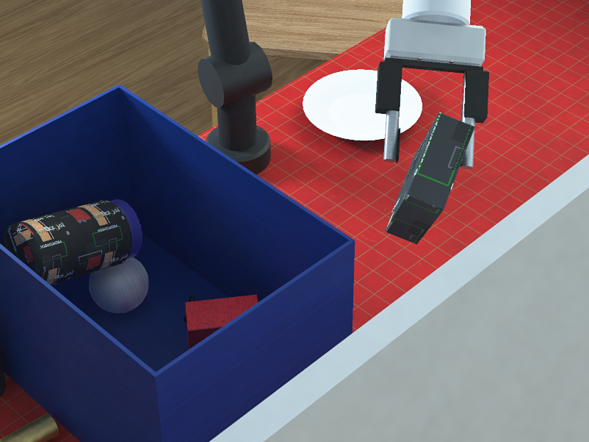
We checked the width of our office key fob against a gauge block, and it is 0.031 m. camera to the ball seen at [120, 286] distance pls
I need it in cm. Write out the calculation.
Actual span: about 6.7 cm
Opposite edges: (92, 299), (148, 277)
Span in pixels = sqrt((148 - 92)^2 + (299 - 277)^2) = 60 px
Focal length: about 1320 px
Depth = focal length * actual span / span in pixels = 1320 * 6.7 / 60 = 147.4 cm
